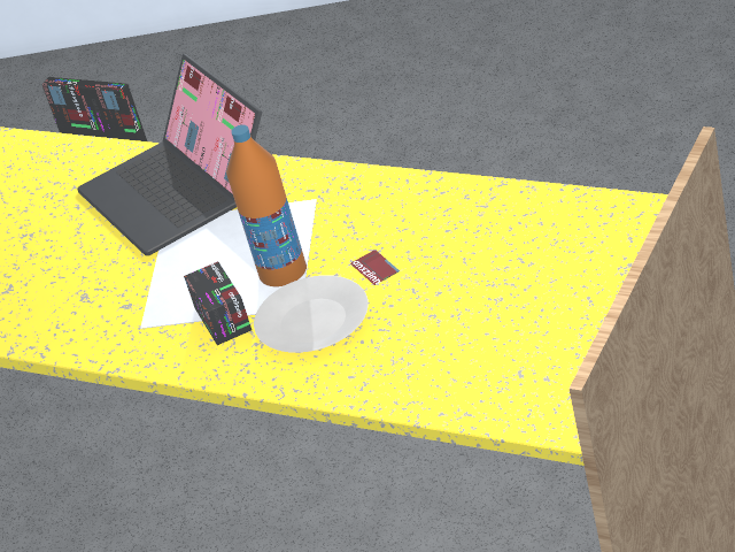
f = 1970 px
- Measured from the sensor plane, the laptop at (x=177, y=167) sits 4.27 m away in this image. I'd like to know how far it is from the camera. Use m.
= 4.27
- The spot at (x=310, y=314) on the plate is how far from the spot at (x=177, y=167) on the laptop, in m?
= 0.64
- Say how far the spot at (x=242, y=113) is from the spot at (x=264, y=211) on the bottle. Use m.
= 0.39
